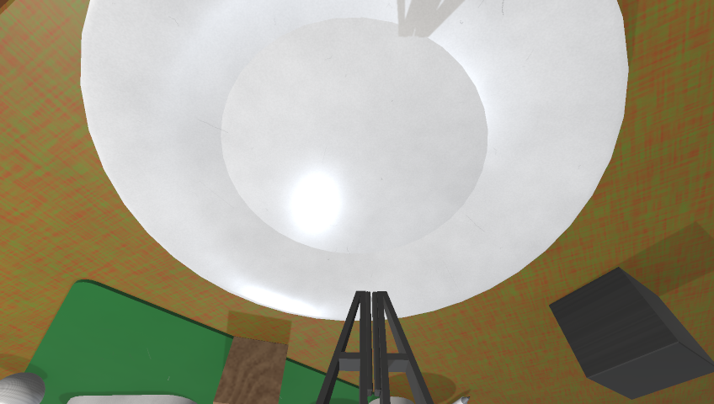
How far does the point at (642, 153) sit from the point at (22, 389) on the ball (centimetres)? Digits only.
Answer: 53
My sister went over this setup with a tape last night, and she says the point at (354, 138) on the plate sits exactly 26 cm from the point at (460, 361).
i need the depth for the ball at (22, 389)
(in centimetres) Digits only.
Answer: 31
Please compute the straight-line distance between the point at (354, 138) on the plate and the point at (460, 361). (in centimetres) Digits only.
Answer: 26
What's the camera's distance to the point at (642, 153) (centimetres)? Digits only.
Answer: 18
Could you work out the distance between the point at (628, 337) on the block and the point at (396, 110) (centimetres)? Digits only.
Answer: 21
